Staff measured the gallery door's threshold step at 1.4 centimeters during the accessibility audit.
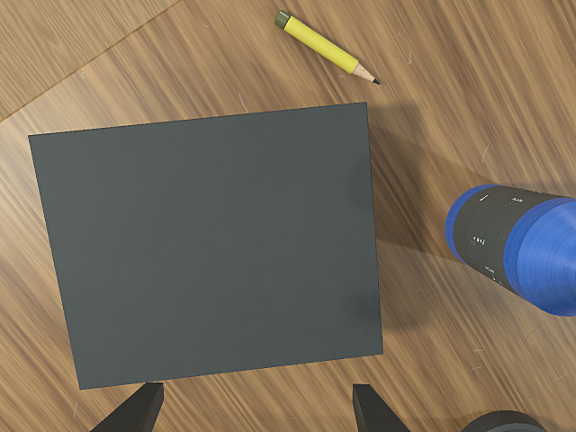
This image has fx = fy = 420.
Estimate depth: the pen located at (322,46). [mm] roughly 293 mm
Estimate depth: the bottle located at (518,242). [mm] roughly 236 mm
